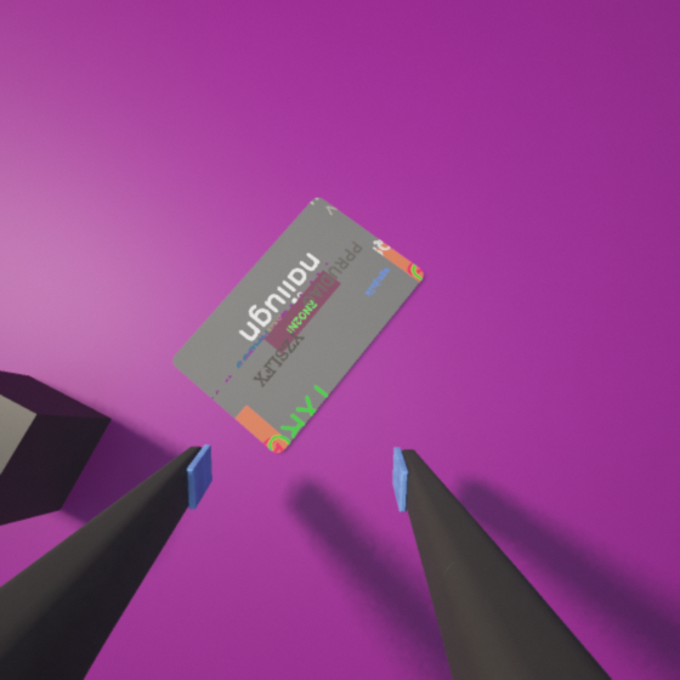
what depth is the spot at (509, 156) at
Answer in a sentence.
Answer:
Relative to the camera, the spot at (509, 156) sits at a depth of 17 centimeters.
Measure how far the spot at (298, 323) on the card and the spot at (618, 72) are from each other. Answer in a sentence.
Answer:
The straight-line distance between the spot at (298, 323) on the card and the spot at (618, 72) is 17 centimeters.
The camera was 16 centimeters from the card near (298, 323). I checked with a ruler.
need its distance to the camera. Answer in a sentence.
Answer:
The z-distance from the camera to the card near (298, 323) is 16 centimeters.
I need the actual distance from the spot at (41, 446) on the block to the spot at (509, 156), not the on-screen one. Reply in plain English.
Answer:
Straight-line distance, the spot at (41, 446) on the block to the spot at (509, 156): 20 centimeters.
